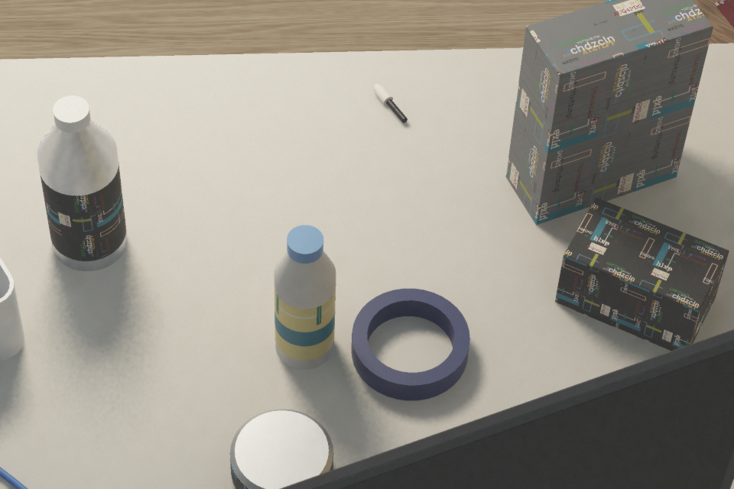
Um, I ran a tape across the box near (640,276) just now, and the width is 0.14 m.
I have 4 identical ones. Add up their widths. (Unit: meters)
0.56 m.
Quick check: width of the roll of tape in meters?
0.1 m.
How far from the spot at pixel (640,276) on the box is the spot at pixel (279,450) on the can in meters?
0.35 m.
